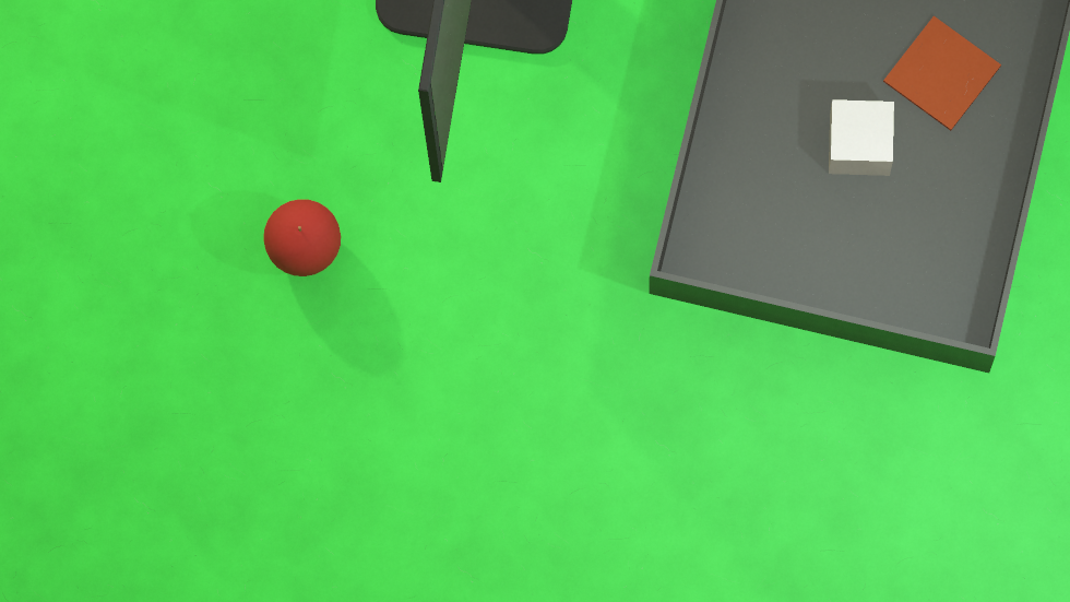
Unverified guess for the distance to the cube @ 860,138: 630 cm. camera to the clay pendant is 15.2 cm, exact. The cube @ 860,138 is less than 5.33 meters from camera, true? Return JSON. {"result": true}
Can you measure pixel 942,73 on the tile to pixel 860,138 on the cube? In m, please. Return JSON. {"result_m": 0.11}
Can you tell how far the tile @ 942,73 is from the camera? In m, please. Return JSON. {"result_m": 4.61}
